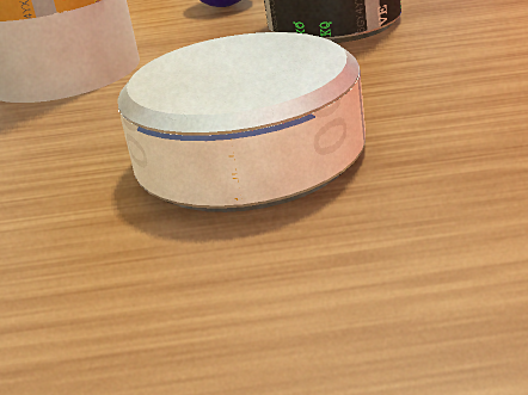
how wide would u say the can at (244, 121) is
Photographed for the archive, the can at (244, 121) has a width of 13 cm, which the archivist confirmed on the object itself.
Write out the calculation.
True span = 13.0 cm, as given
There's nothing to calculate: the width is 13.0 cm.
